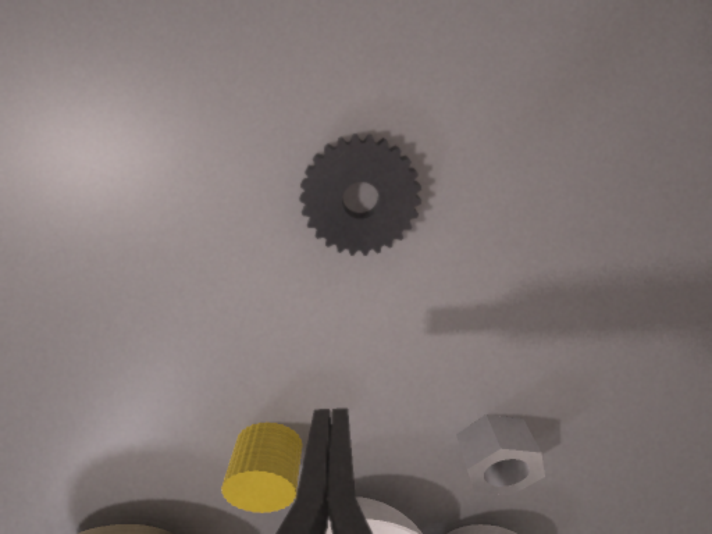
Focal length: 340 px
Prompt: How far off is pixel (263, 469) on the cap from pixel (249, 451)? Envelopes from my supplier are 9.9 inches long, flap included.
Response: Straight-line distance, pixel (263, 469) on the cap to pixel (249, 451): 0.5 inches.

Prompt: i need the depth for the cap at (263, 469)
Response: Along the camera's viewing axis, the cap at (263, 469) is 6.4 inches out.

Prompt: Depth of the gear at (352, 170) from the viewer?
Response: Relative to the camera, the gear at (352, 170) sits at a depth of 4.6 inches.

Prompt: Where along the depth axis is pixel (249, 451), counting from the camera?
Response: The depth at pixel (249, 451) is 6.8 inches.

